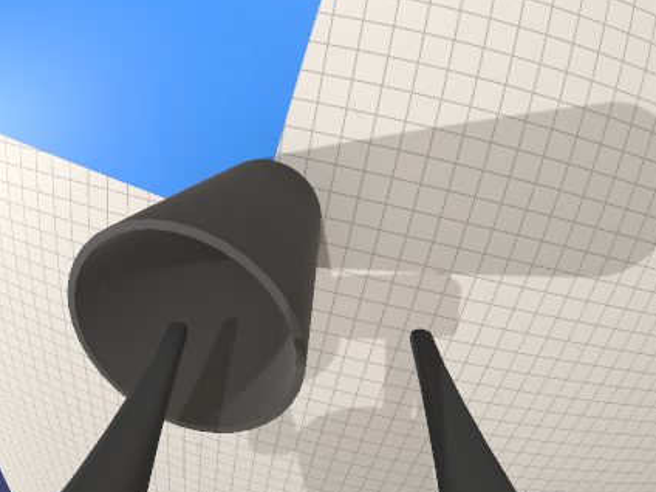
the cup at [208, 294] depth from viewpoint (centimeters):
21.3
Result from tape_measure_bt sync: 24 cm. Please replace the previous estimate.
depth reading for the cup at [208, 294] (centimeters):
24
